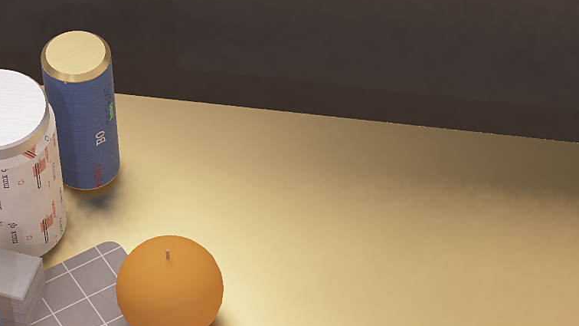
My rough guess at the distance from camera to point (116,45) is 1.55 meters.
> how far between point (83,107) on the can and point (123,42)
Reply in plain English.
The Euclidean distance from point (83,107) on the can to point (123,42) measures 0.26 meters.
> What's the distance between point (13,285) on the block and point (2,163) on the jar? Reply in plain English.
As the crow flies, point (13,285) on the block to point (2,163) on the jar is 0.09 meters.
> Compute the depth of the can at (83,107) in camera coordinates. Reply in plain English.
Along the camera's viewing axis, the can at (83,107) is 1.46 meters out.
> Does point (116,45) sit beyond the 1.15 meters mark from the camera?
Yes
